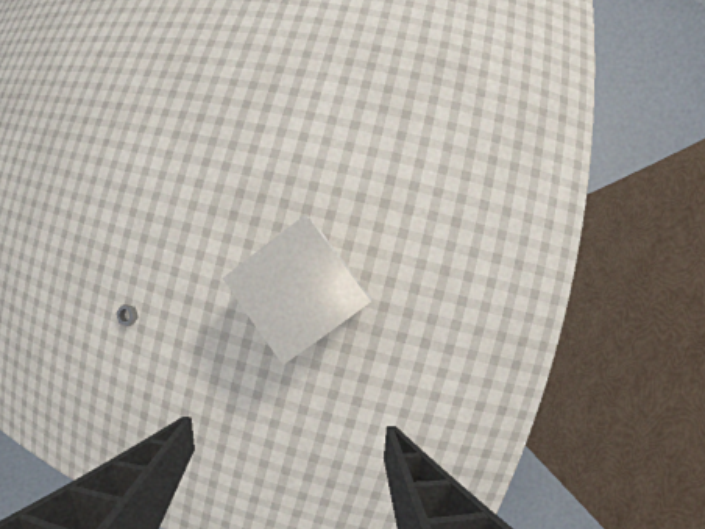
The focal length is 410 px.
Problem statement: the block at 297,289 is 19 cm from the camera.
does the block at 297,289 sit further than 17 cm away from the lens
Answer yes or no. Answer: yes
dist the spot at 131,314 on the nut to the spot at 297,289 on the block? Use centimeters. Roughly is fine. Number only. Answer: 13
